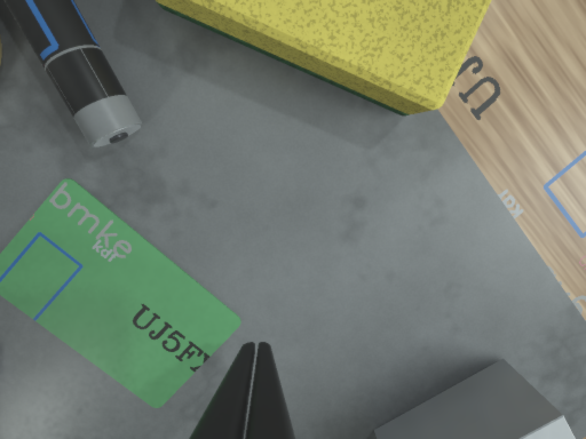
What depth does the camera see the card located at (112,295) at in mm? 148 mm
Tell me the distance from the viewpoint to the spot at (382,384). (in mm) 162 mm
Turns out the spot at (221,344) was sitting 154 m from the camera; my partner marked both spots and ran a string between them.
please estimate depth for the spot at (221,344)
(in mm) About 154 mm, going by the photo. Is 154 m a typo?
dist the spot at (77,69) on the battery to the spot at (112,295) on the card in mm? 82 mm
